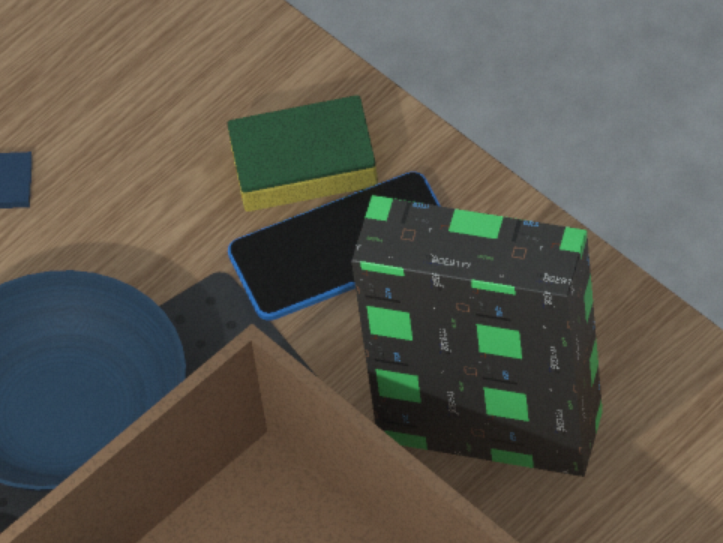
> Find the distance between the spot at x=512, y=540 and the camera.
About 3.86 metres.
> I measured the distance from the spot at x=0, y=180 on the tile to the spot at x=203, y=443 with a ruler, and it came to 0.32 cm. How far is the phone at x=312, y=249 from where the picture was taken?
About 4.15 metres.
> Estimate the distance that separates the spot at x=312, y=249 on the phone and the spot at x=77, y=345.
About 0.19 metres.
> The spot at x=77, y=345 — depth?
About 4.12 metres.
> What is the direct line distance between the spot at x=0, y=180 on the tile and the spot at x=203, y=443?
That 0.32 cm doesn't fit this picture. I'd estimate 0.32 metres.
